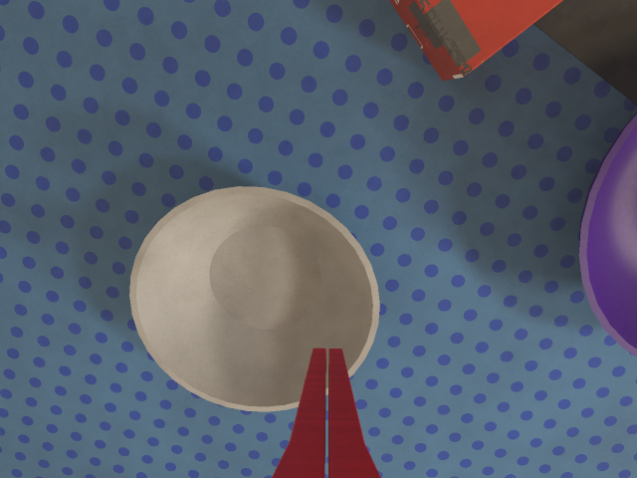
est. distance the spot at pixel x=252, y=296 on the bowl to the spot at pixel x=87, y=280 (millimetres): 91
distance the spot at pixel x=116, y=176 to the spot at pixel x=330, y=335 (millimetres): 134
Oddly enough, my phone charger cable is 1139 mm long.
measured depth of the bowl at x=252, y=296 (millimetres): 221
